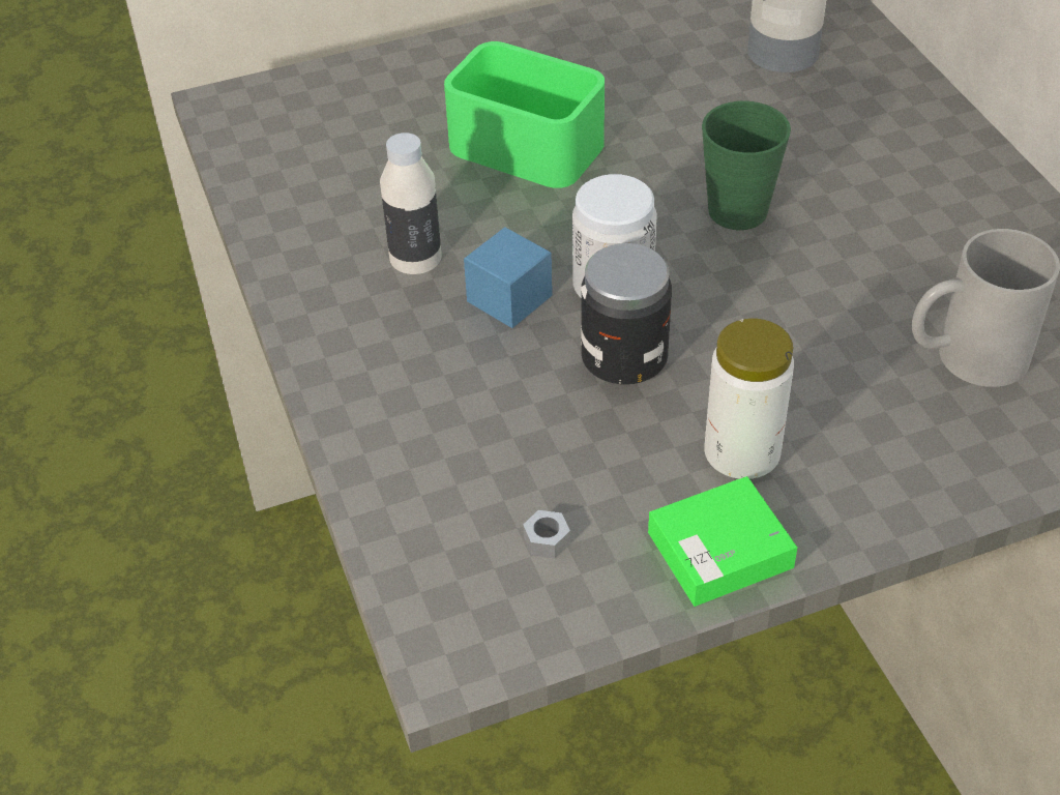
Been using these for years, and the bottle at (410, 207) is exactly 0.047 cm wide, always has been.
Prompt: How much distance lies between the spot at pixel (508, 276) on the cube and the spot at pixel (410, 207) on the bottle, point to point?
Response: 0.112 m.

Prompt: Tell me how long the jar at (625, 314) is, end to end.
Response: 0.118 m.

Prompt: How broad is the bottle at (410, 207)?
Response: 0.047 cm can't be right. It looks like about 0.047 m.

